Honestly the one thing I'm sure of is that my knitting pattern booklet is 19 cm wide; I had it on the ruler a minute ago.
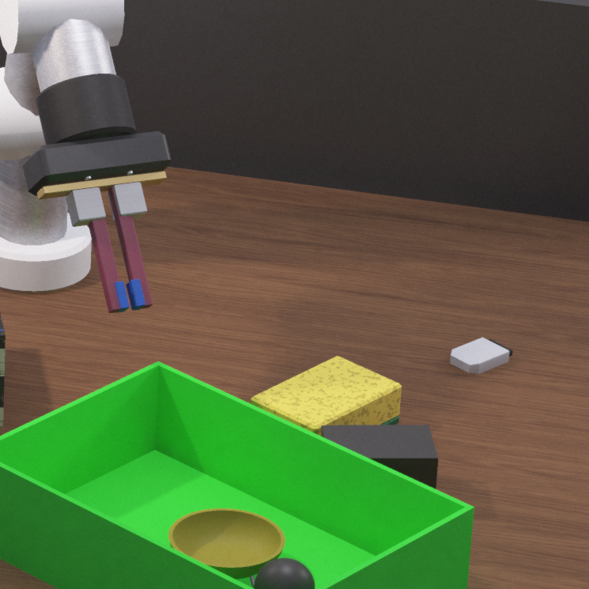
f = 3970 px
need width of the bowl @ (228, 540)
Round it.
7 cm
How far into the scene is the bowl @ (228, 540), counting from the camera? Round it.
286 cm
